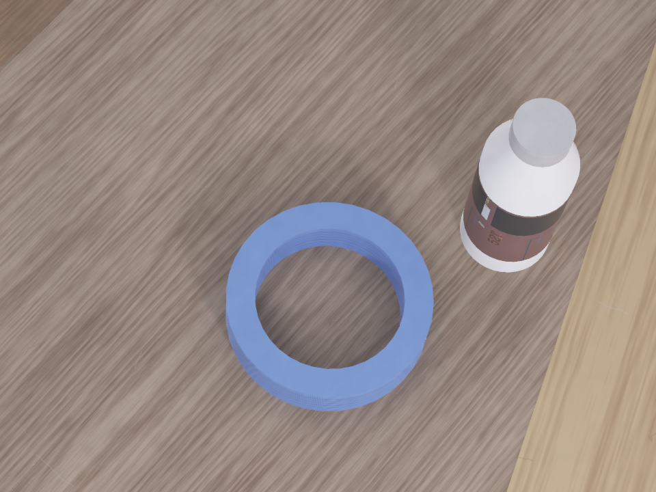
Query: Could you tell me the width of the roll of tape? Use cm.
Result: The roll of tape has a width of 10.4 centimeters.
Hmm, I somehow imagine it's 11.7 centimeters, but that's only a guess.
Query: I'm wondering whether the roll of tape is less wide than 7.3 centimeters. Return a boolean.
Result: false
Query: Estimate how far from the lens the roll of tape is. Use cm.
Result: Along the camera's viewing axis, the roll of tape is 95.7 centimeters out.
